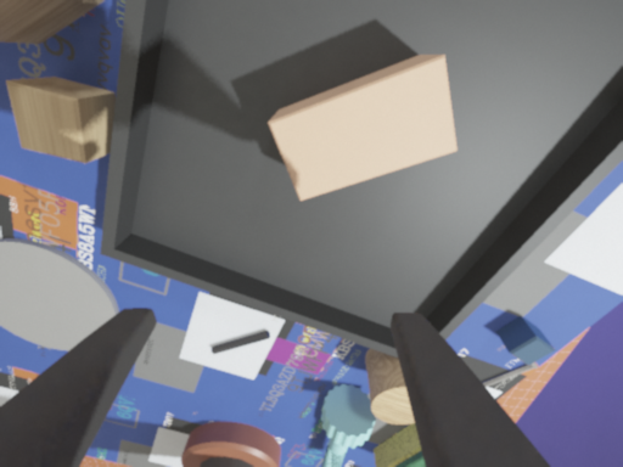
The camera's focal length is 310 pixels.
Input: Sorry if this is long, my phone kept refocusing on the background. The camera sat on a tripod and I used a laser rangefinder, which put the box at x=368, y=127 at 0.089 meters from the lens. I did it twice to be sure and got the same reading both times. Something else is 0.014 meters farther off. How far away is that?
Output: 0.103 meters
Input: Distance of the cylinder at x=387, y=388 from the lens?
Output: 0.15 meters
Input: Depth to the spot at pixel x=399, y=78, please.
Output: 0.082 meters
